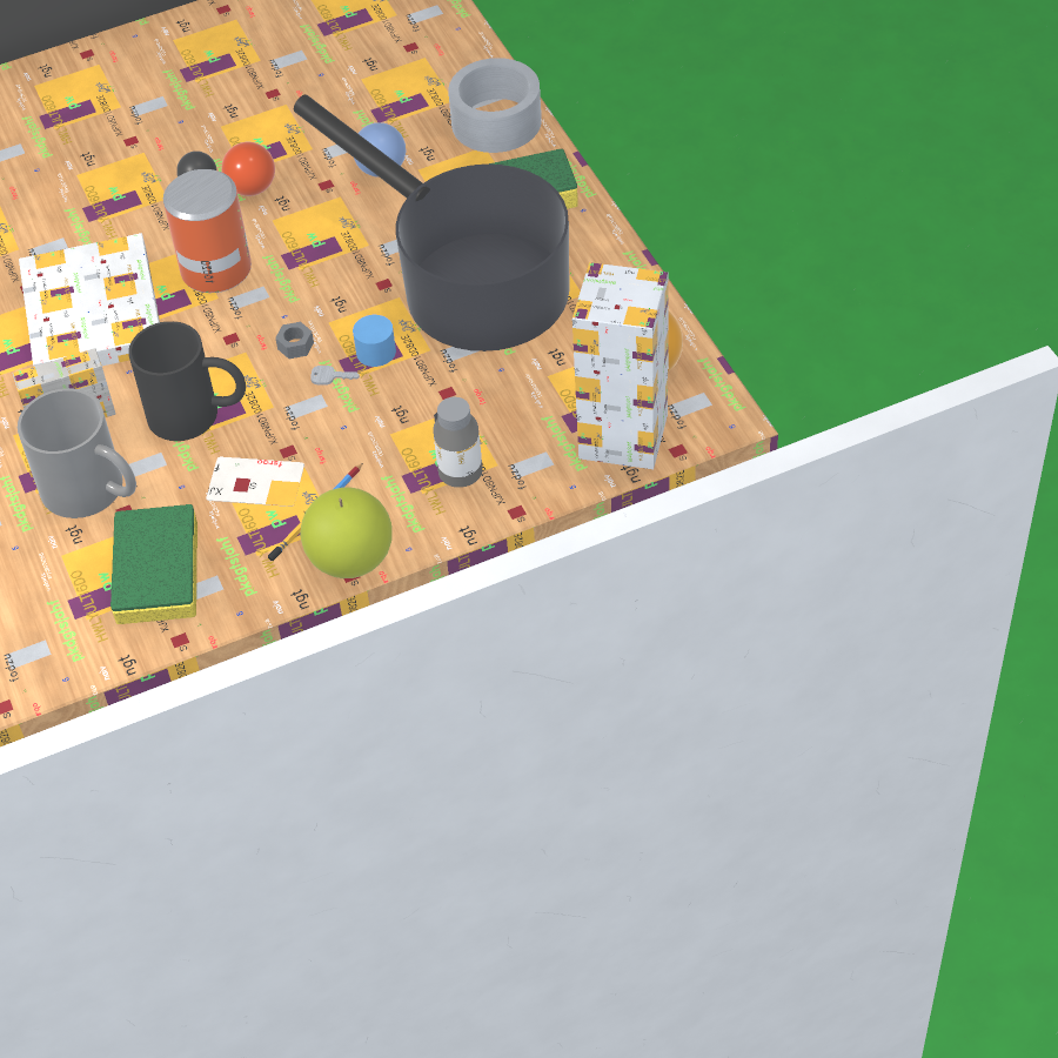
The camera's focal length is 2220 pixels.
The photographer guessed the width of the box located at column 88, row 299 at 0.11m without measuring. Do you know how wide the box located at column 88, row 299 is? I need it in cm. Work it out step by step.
Distance ≈ 225.0 cm
Opposite edges: (28, 317), (153, 293)
Apparent size = √((153 - 28)² + (317 - 293)²) = 127 px
Physical size = distance · apparent size / focal length = 225.0 · 127 / 2220 = 12.9 cm
